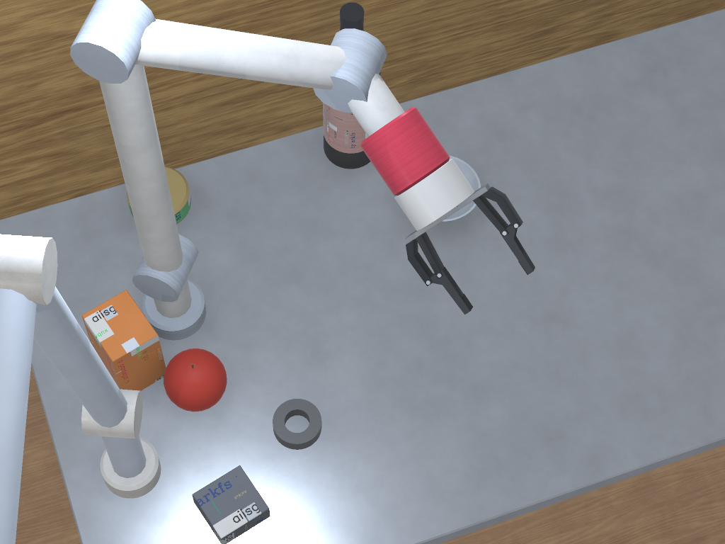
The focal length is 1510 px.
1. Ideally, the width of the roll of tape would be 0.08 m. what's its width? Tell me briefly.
About 0.06 m across.
